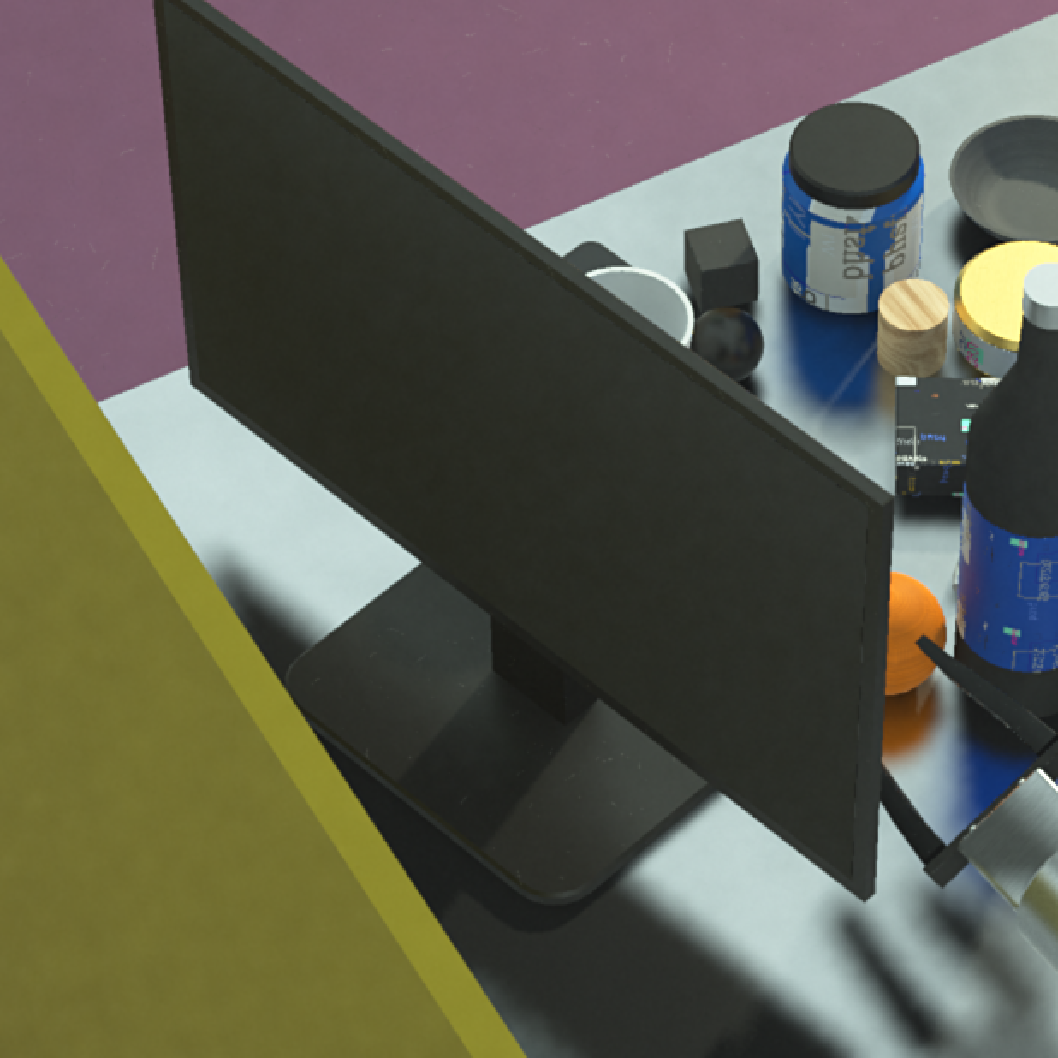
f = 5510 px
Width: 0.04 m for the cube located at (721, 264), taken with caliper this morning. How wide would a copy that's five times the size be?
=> It works out to 0.2 m.
